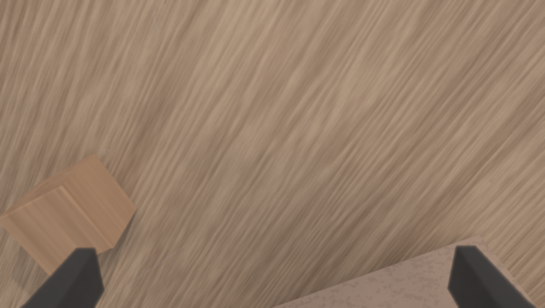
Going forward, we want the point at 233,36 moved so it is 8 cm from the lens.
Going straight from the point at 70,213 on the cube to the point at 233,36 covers 7 cm.
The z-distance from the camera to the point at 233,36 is 13 cm.
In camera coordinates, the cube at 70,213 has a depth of 12 cm.
